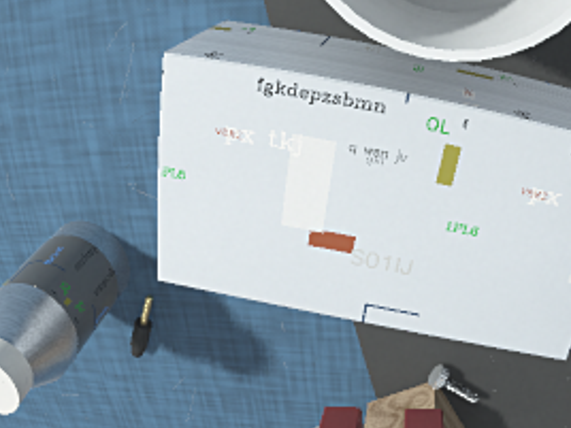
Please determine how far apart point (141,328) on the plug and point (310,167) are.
16.2 centimeters
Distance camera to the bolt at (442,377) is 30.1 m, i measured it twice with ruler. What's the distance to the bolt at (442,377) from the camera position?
That 30.1 m doesn't fit this picture. I'd estimate 30.1 centimeters.
